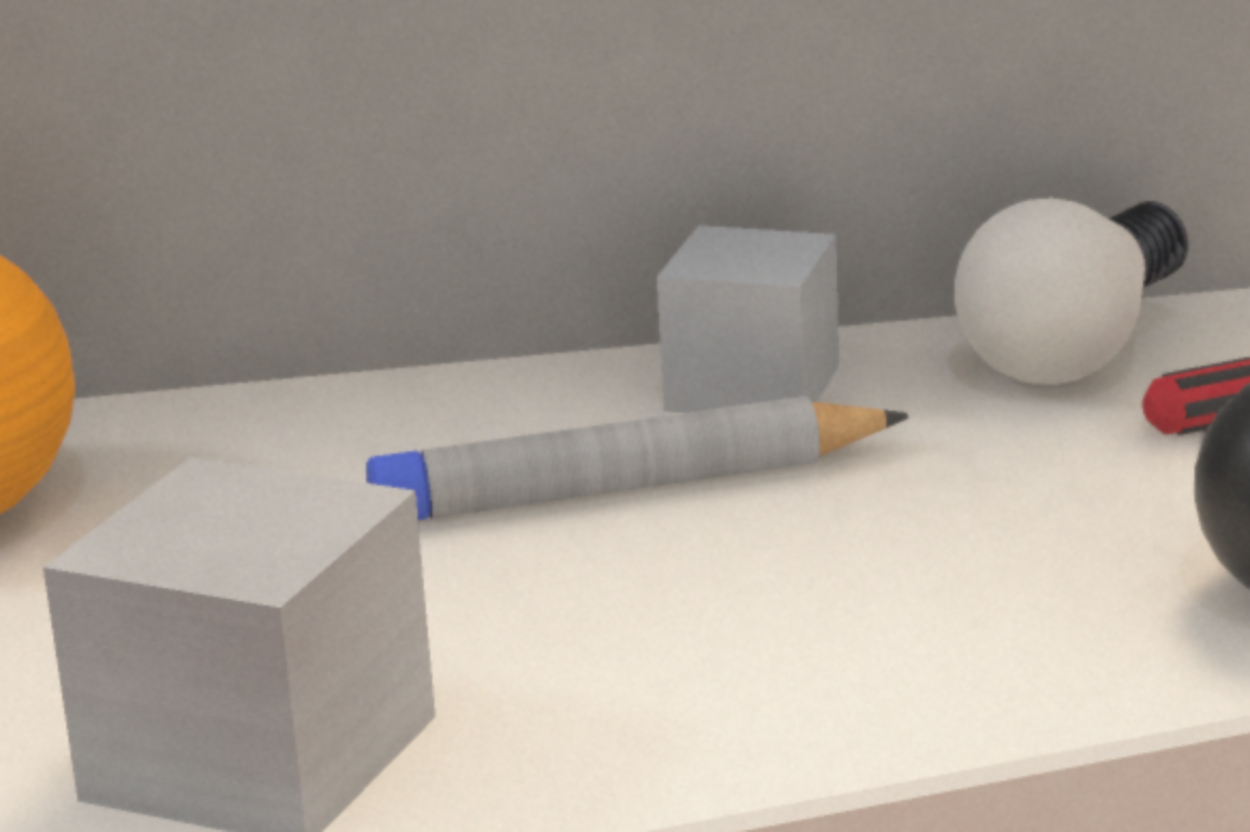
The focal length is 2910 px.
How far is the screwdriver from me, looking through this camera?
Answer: 57.1 cm
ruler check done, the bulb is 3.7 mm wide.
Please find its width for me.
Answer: That 3.7 mm doesn't fit this picture. I'd estimate 3.7 cm.
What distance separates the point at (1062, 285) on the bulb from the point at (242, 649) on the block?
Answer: 20.3 cm
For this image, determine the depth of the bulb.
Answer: 57.7 cm
